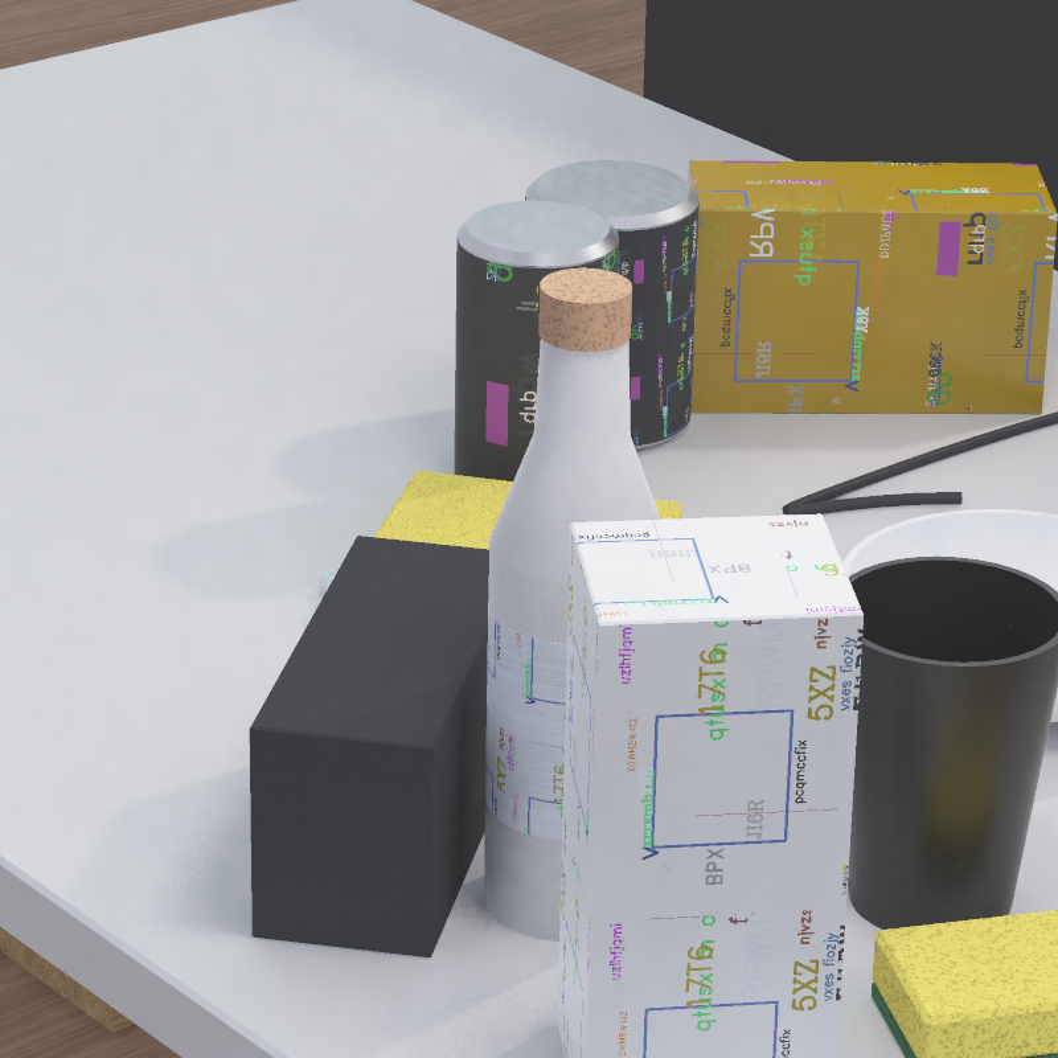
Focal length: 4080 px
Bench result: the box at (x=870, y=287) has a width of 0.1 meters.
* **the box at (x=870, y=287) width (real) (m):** 0.1
